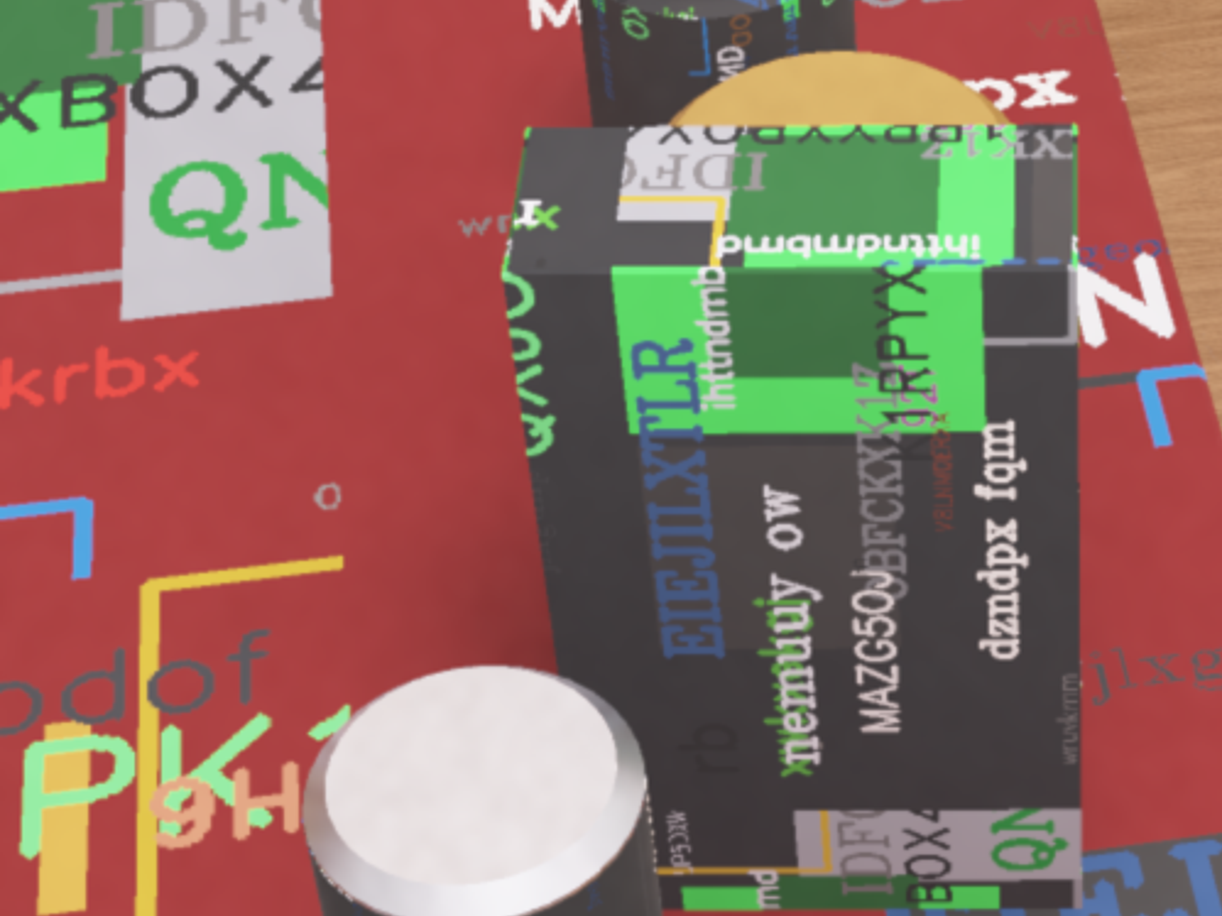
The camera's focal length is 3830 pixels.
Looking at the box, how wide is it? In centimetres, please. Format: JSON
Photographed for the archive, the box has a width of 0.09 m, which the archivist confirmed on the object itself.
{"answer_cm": 9}
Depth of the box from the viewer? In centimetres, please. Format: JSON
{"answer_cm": 63.3}
